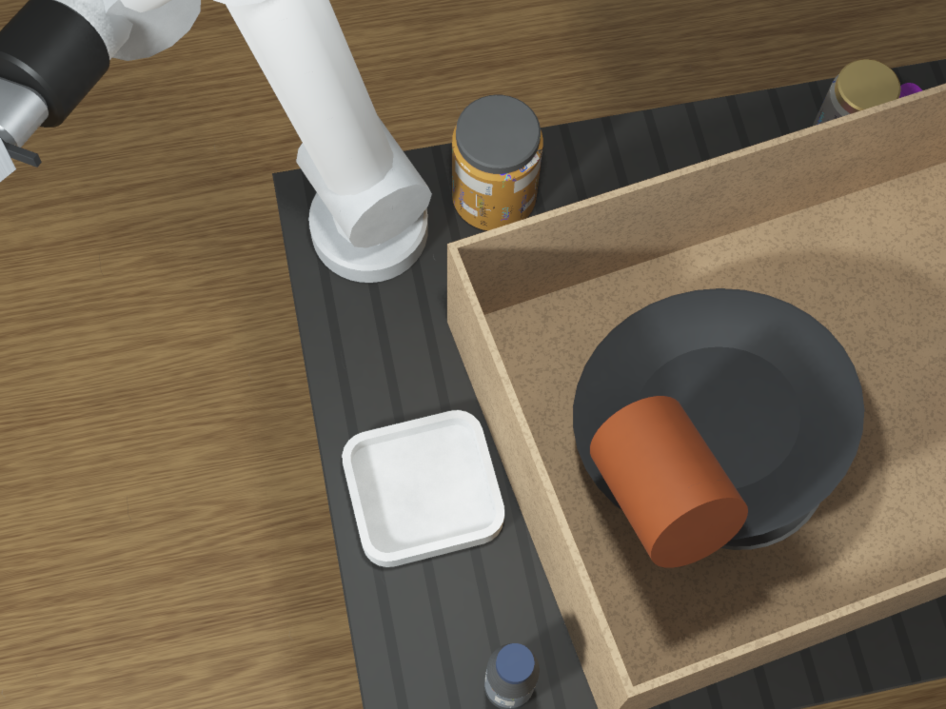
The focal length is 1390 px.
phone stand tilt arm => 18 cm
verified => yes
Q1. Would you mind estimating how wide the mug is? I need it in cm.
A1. 8 cm

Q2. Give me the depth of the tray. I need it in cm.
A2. 127 cm

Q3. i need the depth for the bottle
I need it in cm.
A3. 109 cm

